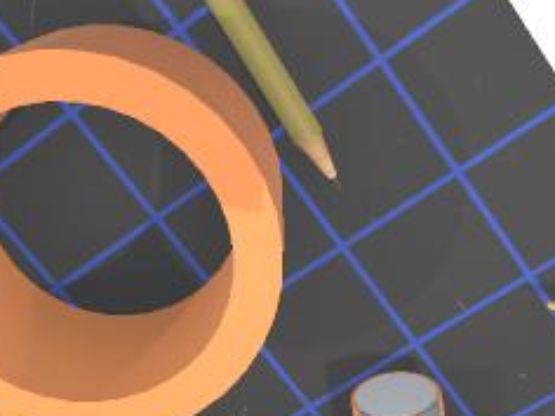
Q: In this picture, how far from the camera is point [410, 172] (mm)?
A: 230mm
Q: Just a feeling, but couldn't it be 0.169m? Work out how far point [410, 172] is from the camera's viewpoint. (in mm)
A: 230mm
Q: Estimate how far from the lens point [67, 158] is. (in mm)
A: 229mm
